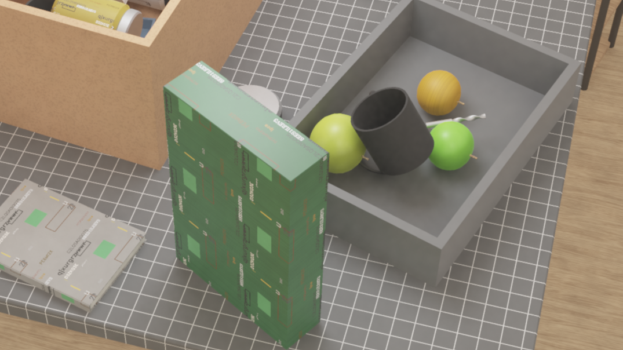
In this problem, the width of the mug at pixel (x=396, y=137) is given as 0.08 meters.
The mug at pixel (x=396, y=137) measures 0.08 meters across.
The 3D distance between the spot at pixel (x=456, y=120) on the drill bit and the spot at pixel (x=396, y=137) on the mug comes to 0.16 meters.
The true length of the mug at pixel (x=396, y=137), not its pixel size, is 0.12 meters.
